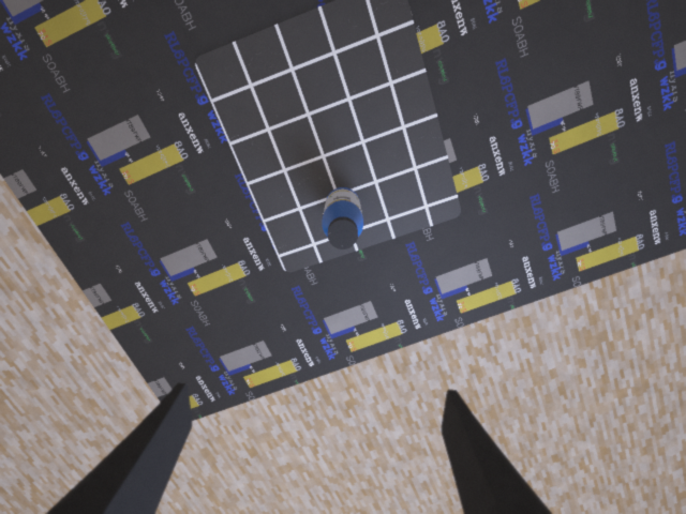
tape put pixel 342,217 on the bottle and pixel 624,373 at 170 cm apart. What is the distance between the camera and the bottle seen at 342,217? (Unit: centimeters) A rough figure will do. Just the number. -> 38
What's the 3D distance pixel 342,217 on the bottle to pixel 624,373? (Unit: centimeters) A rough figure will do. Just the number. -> 170
